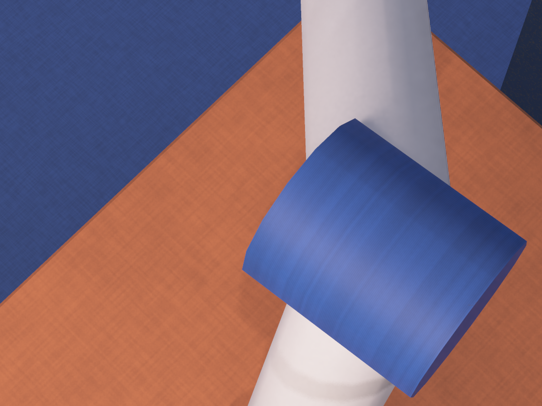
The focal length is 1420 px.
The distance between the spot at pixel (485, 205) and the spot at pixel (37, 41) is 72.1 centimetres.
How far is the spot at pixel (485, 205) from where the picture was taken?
60.9 centimetres from the camera.

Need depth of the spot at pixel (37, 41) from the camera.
125 centimetres from the camera.

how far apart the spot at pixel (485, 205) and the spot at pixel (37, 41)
It comes to 72.1 centimetres.

